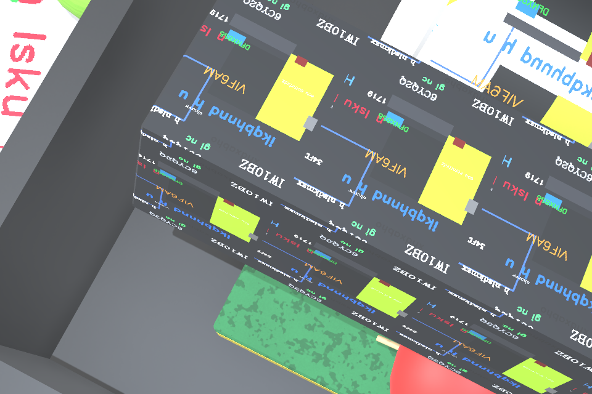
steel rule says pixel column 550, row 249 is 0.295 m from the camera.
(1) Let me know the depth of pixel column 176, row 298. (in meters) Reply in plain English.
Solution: The depth is 0.465 m.
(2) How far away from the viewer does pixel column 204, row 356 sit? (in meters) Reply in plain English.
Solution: 0.46 m from the camera.
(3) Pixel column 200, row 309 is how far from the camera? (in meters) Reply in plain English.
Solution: 0.464 m from the camera.
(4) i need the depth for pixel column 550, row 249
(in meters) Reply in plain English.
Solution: 0.295 m from the camera.
